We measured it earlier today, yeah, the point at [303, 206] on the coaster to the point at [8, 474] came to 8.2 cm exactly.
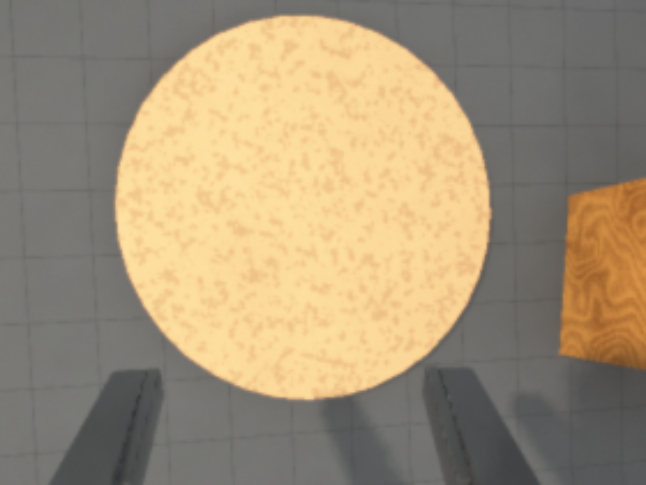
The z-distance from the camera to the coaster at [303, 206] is 14.5 cm.
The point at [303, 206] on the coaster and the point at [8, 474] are 8.2 cm apart.
